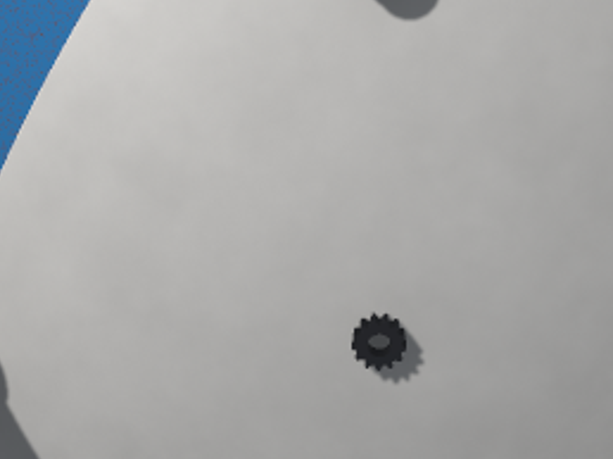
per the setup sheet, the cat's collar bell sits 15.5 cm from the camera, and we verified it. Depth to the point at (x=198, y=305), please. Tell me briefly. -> It's 42.9 cm away.
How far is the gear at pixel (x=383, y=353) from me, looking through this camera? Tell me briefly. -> 41.1 cm, roughly.
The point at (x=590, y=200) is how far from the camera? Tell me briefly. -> About 38.4 cm.
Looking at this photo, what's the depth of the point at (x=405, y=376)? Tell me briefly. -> Somewhere near 42.3 cm.
